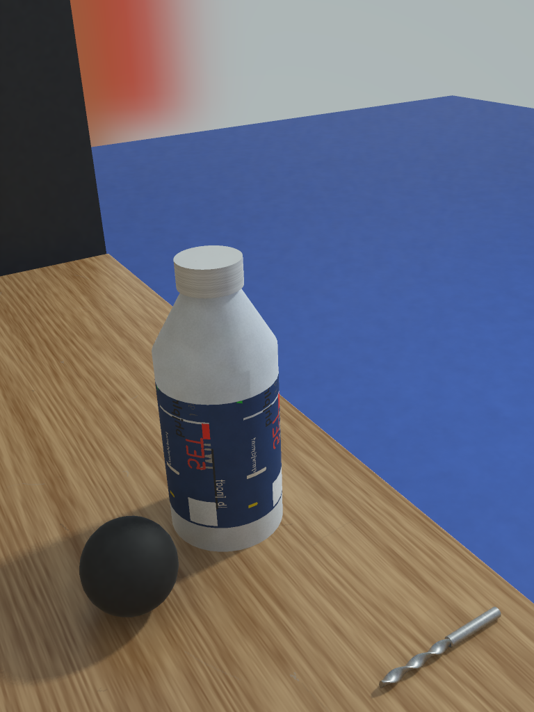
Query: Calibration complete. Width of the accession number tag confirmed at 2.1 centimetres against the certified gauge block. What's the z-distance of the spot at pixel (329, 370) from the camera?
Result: 198.4 centimetres
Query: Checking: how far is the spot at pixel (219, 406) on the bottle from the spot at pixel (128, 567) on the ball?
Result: 7.6 centimetres
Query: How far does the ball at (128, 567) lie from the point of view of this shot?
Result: 29.9 centimetres
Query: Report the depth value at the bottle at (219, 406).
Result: 31.7 centimetres
